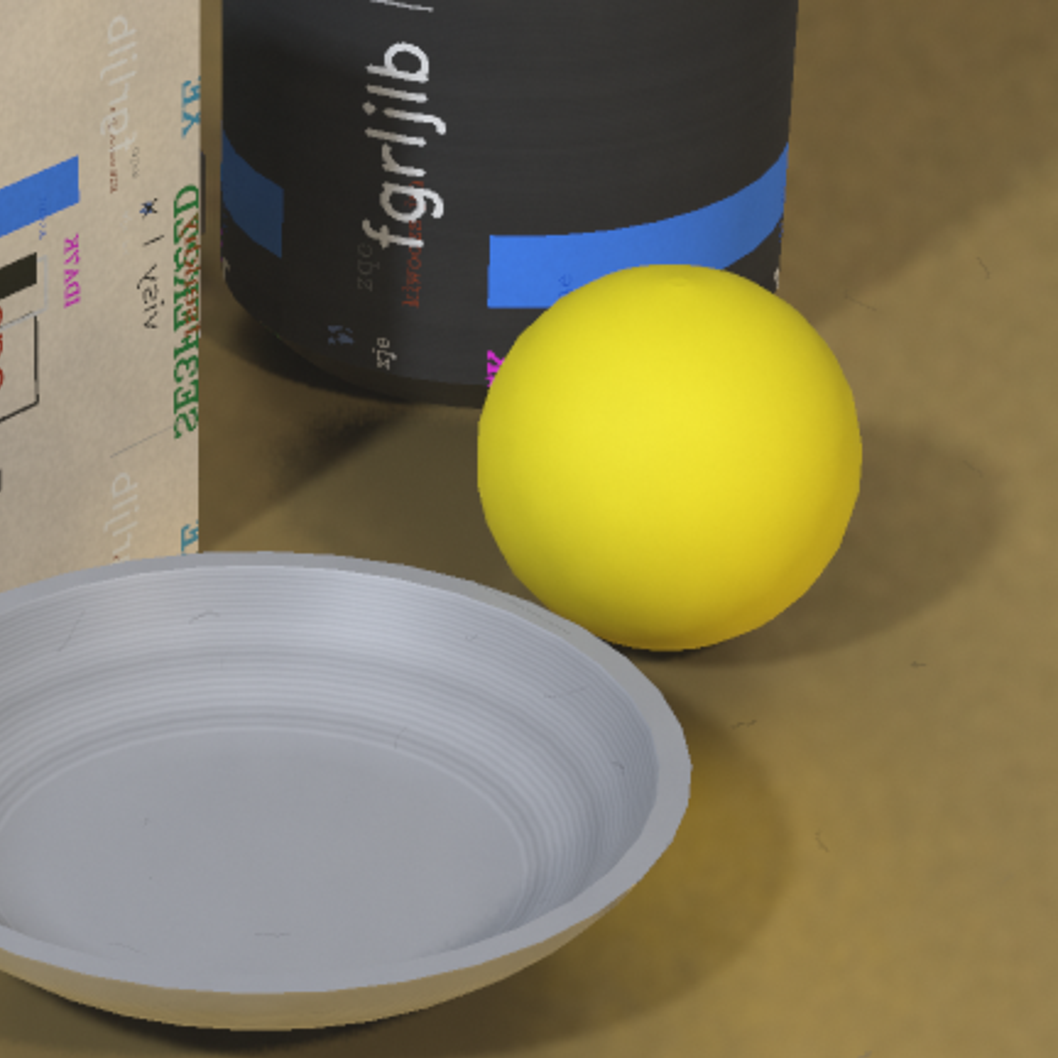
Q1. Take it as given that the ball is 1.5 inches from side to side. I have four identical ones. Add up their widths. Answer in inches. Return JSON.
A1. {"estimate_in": 6}

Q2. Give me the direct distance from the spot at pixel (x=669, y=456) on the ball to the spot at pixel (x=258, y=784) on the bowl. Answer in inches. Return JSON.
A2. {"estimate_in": 2.1}

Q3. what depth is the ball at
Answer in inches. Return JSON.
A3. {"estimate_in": 19.8}

